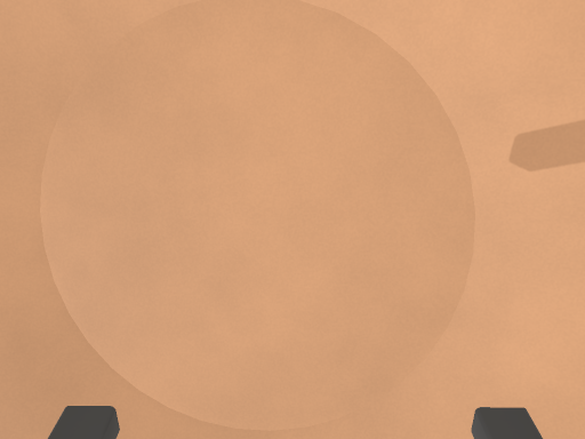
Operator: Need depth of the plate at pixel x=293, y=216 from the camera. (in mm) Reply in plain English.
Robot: Close to 145 mm.
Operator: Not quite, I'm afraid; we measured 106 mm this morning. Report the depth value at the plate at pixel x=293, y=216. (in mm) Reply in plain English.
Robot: 106 mm.
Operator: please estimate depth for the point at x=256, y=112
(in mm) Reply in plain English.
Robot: It's 103 mm away.
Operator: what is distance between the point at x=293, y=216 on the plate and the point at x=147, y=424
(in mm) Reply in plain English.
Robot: 64 mm
